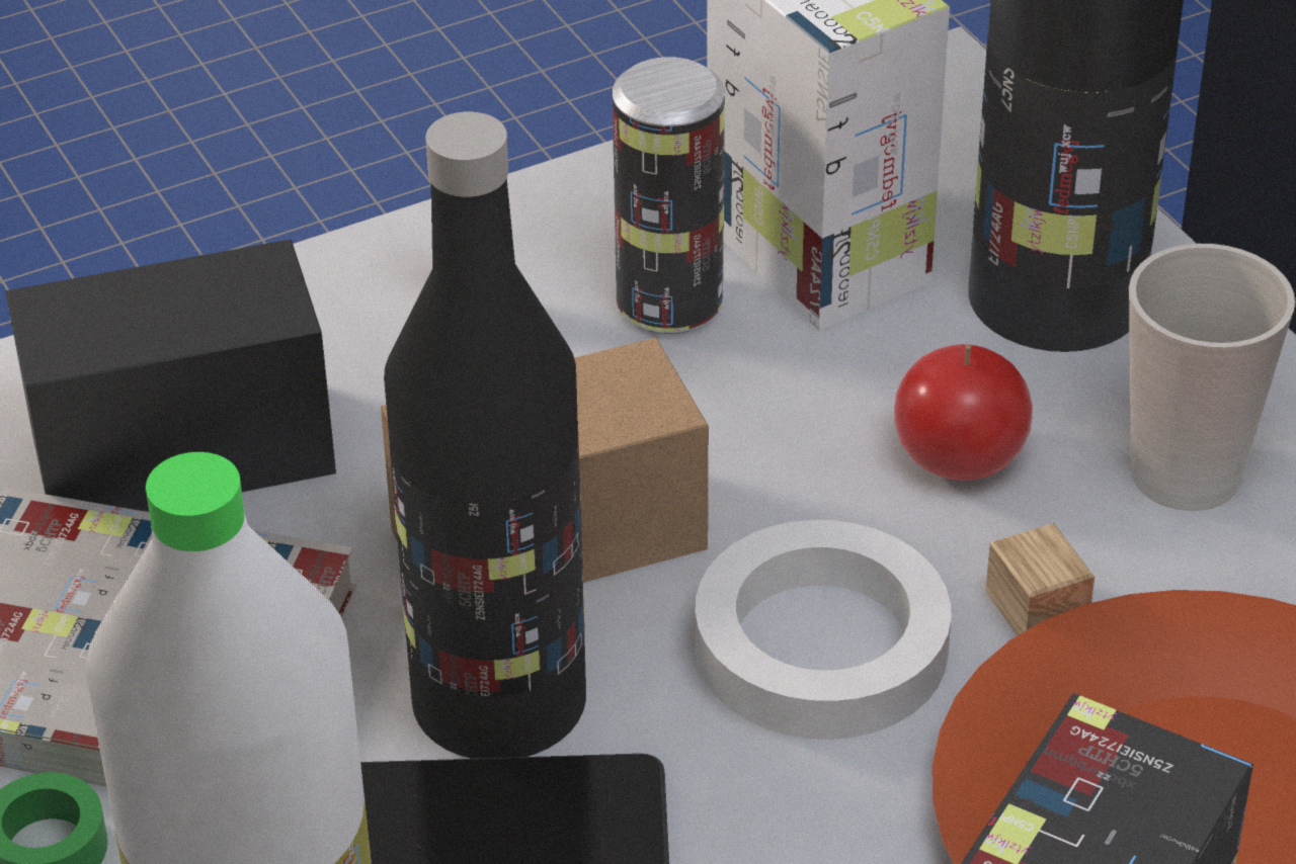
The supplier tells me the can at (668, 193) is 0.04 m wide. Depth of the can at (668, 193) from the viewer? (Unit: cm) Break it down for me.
Physical size = 4.0 cm (from the question)
Opposite edges: (615, 195), (723, 195)
Apparent size = 723 - 615 = 108 px
Focal length ≈ 3110 px
Distance = focal length * physical size / apparent size = 3110 * 4.0 / 108 = 115.2 cm
